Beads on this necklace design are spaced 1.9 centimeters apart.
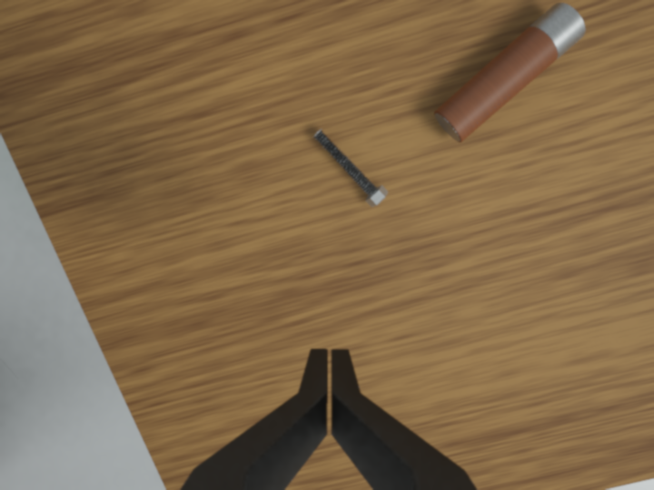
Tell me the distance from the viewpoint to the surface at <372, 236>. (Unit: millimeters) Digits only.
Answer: 215
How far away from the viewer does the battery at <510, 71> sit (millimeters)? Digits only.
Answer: 179
